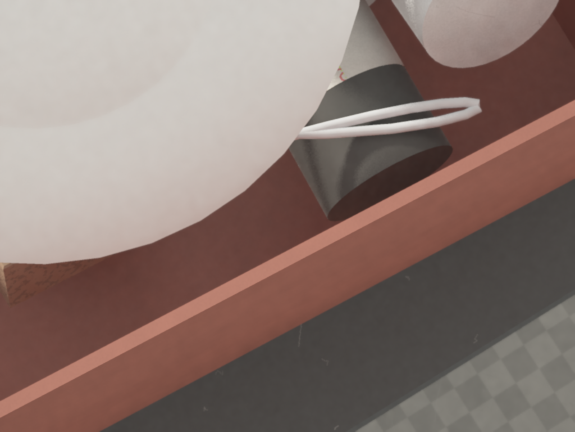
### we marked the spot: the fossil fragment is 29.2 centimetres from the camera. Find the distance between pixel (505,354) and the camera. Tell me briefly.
About 138.9 centimetres.

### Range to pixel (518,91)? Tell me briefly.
About 57.7 centimetres from the camera.

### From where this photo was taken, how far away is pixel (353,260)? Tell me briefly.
Maybe 45.2 centimetres.

